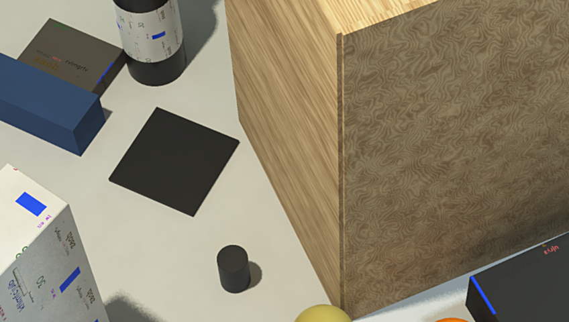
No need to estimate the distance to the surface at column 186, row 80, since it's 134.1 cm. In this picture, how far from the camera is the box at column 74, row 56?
133.4 cm
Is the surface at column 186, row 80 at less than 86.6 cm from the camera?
no
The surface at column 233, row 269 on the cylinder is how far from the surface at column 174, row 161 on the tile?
15.4 cm
